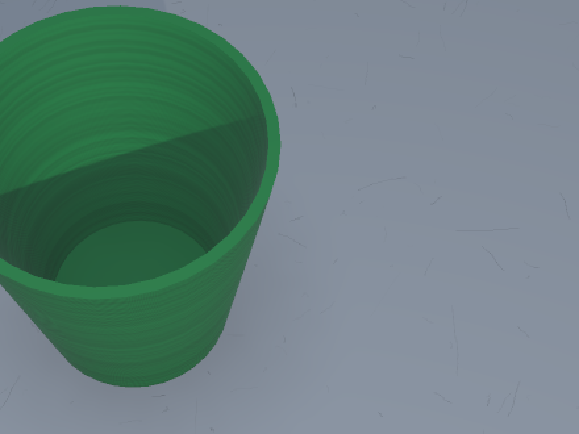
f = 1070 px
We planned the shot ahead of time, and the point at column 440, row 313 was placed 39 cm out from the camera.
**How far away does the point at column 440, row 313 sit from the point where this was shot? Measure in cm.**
39 cm

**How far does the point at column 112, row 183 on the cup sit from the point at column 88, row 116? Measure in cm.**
3.7 cm

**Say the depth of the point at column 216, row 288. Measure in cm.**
30.3 cm

